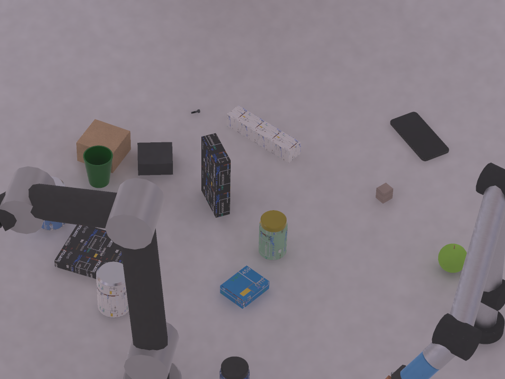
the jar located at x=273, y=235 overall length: 0.12 meters
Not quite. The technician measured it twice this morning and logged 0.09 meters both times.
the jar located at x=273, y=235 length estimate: 0.09 meters
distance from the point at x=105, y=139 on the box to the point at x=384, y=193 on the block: 0.52 meters
